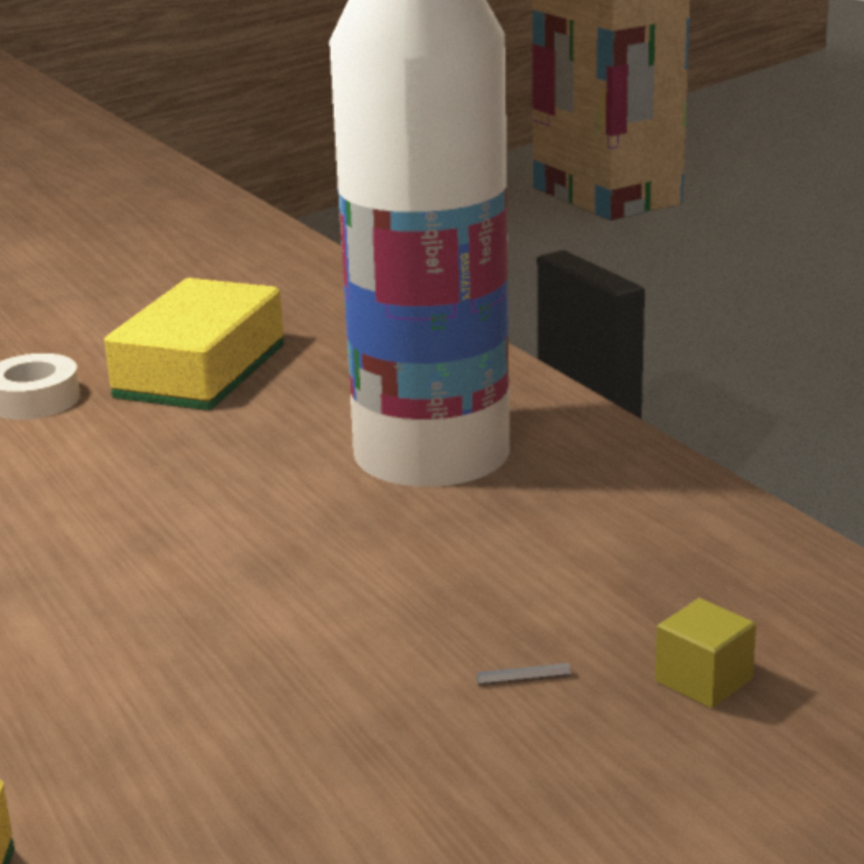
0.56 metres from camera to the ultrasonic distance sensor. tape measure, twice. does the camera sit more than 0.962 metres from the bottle Nope.
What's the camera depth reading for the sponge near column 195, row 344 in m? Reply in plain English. Around 0.935 metres.
